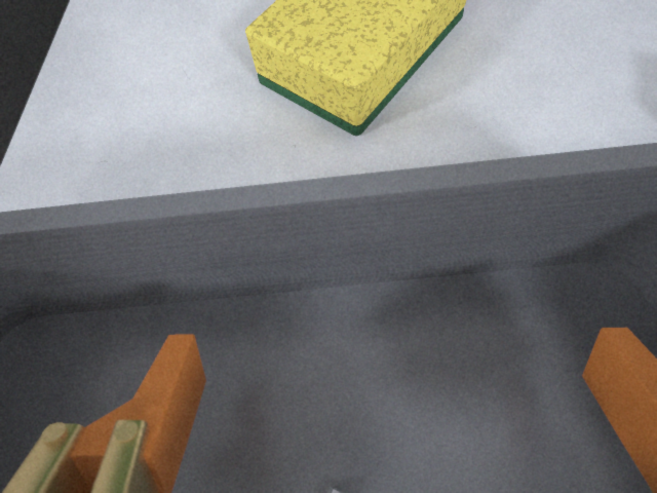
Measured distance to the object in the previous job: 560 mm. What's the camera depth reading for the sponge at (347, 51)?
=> Around 180 mm
